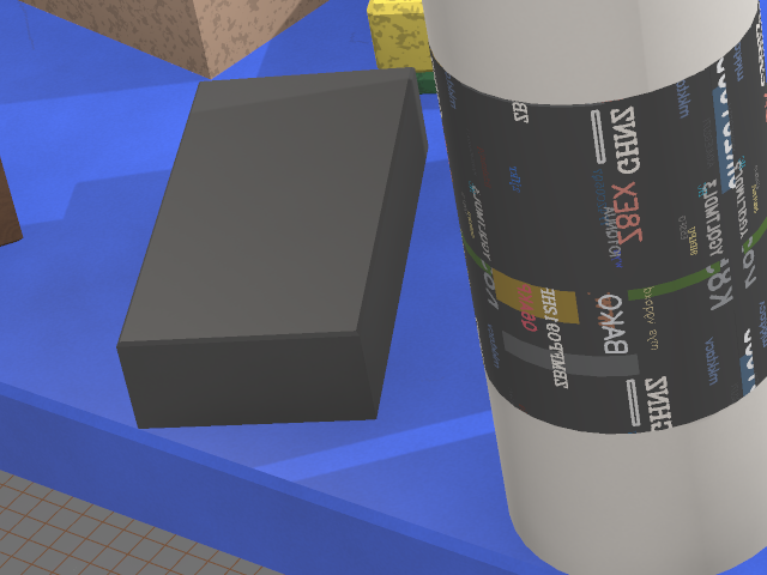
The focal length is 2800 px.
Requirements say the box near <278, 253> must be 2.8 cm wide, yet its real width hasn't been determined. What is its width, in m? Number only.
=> 0.058
